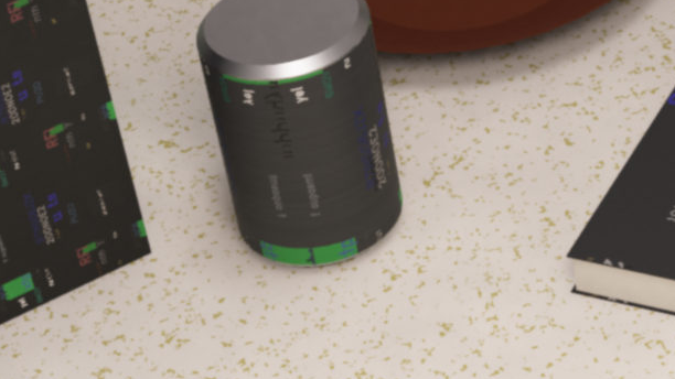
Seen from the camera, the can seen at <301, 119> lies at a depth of 105 centimetres.
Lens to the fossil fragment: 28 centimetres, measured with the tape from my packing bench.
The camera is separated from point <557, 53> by 120 centimetres.
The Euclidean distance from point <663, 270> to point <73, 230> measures 26 centimetres.
